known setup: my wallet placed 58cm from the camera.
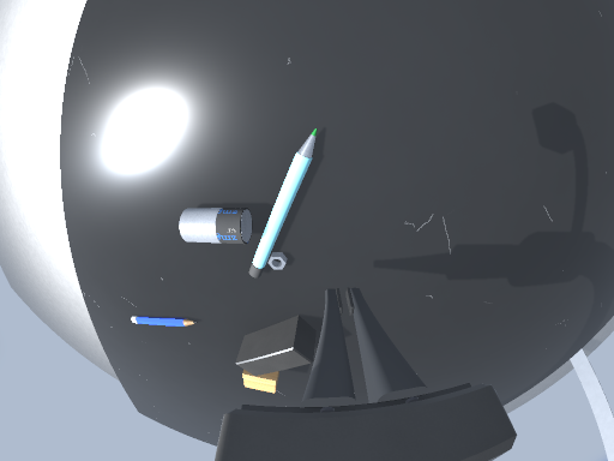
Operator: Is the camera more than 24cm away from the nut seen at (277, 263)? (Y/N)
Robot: N
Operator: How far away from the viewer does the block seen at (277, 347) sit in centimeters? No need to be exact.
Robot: Estimated at 21cm.
